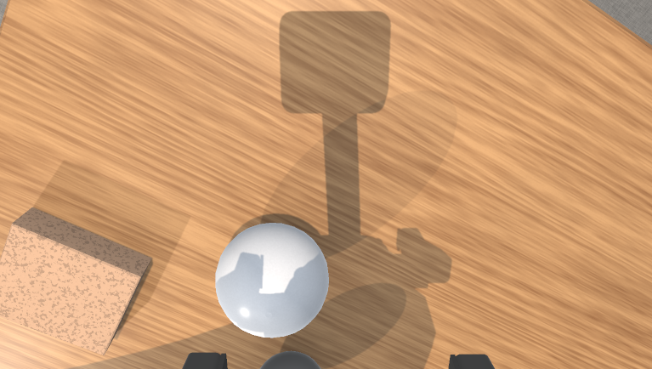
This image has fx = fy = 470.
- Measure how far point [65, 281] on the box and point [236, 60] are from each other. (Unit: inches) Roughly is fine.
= 6
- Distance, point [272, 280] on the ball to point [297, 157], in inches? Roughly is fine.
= 3
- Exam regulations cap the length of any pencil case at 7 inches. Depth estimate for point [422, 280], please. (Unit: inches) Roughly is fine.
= 11
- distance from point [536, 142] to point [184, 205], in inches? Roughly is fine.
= 7
